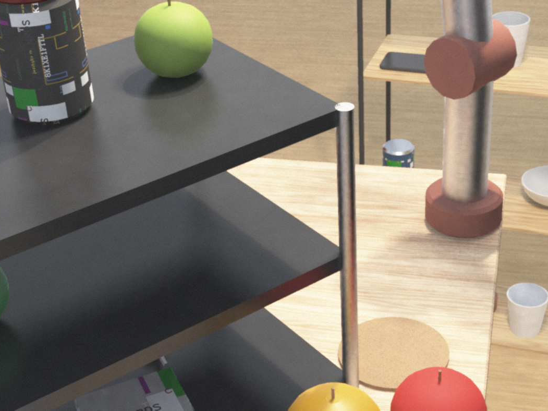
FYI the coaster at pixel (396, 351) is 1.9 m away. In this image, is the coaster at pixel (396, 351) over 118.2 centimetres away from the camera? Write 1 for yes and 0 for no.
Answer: 1
